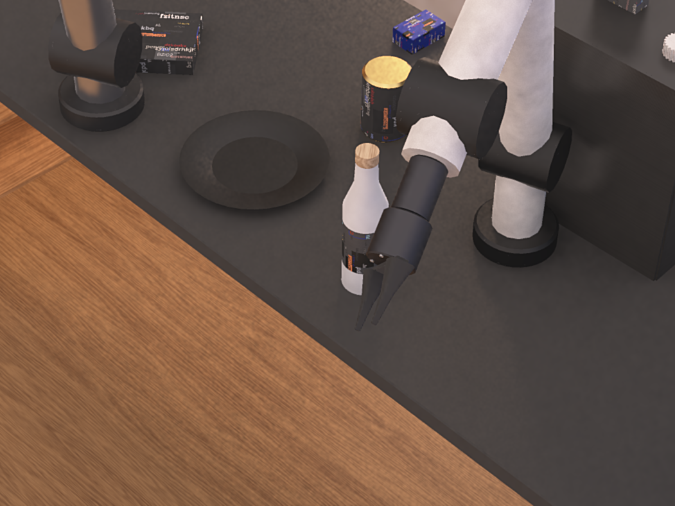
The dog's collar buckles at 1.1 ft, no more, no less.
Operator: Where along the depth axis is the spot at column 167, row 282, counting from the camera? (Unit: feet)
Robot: 10.8 ft
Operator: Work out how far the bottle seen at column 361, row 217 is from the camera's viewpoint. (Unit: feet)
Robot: 6.9 ft
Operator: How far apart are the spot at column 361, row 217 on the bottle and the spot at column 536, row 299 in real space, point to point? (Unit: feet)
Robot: 0.9 ft
